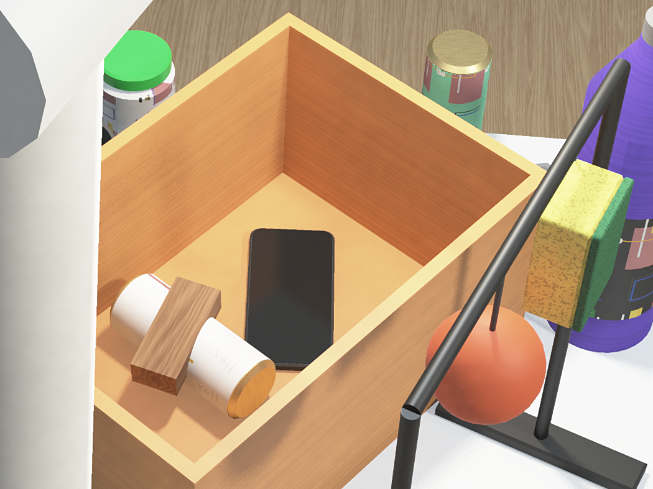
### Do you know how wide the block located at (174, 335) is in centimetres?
Around 3.6 centimetres.

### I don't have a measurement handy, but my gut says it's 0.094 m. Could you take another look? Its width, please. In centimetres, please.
Around 3.6 centimetres.

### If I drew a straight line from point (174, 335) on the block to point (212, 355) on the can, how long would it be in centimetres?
Around 3.4 centimetres.

